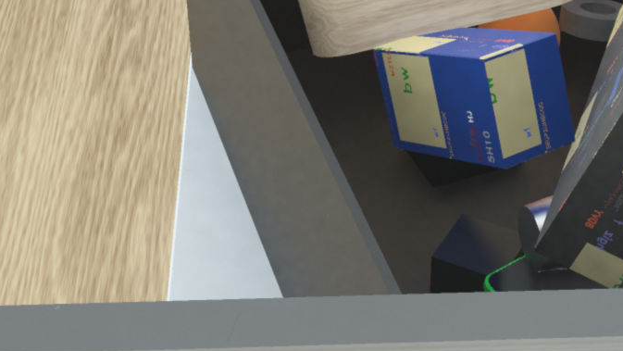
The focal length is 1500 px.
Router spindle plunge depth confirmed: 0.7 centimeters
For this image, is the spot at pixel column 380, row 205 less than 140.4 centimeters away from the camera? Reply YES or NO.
YES
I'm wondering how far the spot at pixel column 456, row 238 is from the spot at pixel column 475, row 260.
2.7 centimeters
